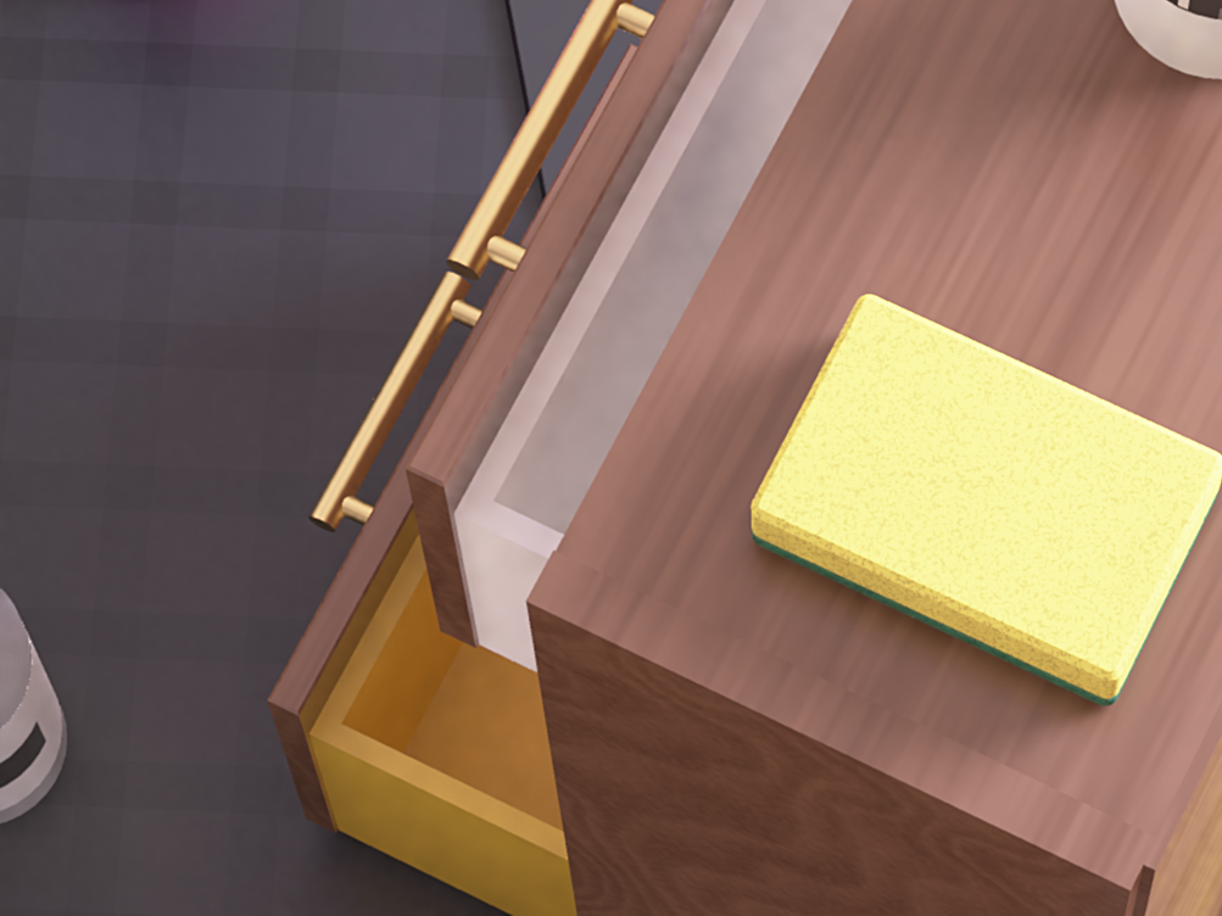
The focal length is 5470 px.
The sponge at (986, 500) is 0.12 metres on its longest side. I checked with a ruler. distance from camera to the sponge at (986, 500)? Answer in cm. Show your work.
True span = 12.0 cm (from the question)
Opposite edges: (800, 411), (1172, 585)
Apparent span = √((1172 − 800)² + (585 − 411)²) = 411 px
Distance = focal length × true span ÷ apparent span = 5470 × 12.0 ÷ 411 = 159.7 cm
